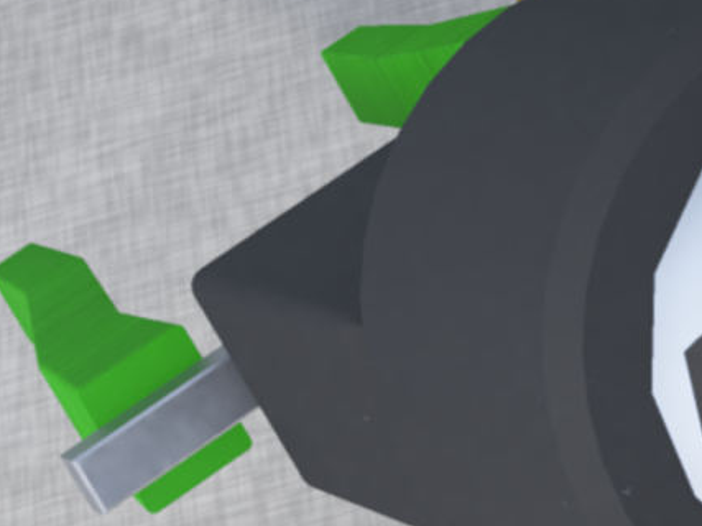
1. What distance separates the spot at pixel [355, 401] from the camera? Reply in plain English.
Looks like 468 mm.
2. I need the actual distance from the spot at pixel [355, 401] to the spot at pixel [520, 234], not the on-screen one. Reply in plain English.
It comes to 62 mm.
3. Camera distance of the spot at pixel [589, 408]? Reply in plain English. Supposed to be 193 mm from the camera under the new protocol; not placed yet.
Its depth is about 403 mm.
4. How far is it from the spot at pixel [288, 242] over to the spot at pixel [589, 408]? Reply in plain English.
Looks like 99 mm.
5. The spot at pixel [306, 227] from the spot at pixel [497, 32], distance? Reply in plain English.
Straight line: 57 mm.
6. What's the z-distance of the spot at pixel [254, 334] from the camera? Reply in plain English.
It's about 490 mm away.
